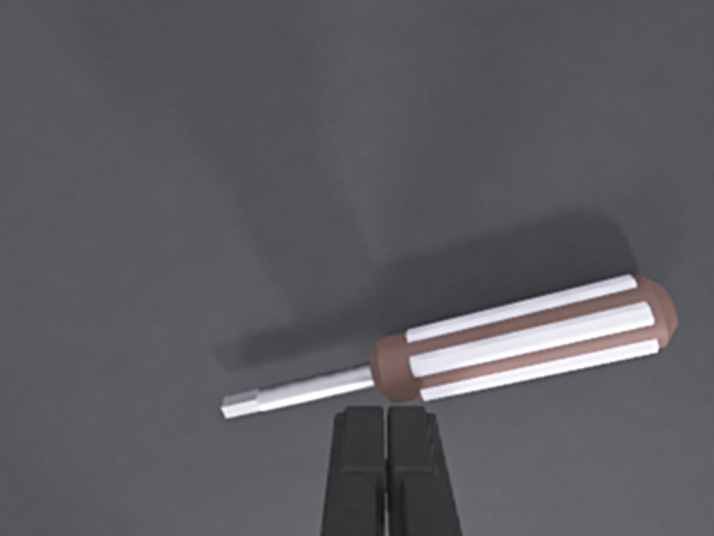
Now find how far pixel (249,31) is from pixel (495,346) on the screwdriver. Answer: 83 mm.
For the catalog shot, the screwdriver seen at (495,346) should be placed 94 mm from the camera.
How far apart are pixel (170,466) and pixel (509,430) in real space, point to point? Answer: 95 mm.
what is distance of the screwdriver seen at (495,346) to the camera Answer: 88 mm.
